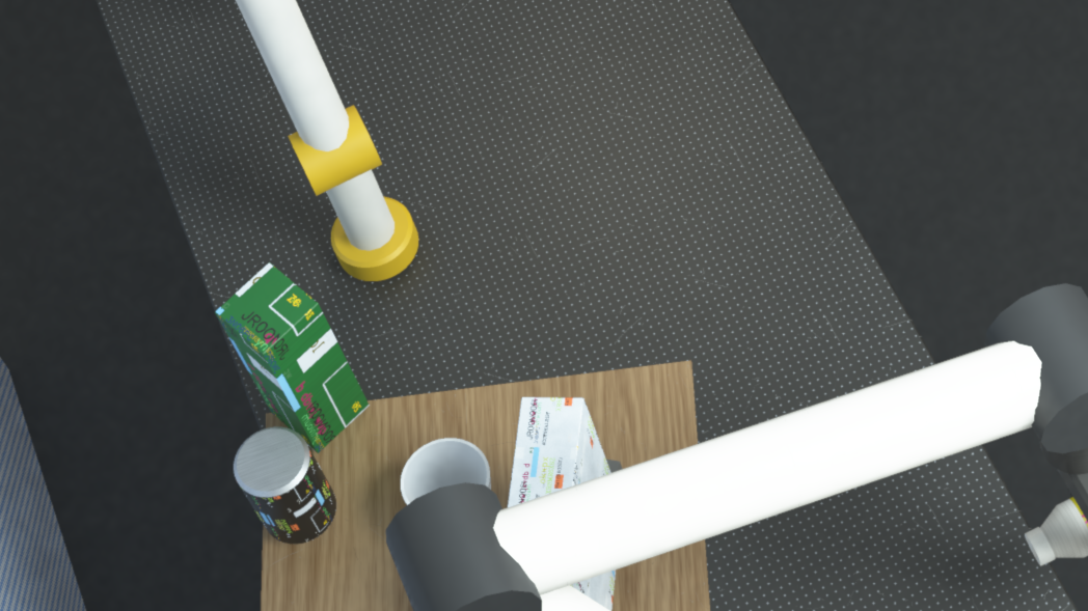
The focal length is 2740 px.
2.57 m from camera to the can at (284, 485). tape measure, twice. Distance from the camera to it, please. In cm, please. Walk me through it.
Distance from the camera = 257.0 cm (your figure)
So the depth is 257.0 cm.
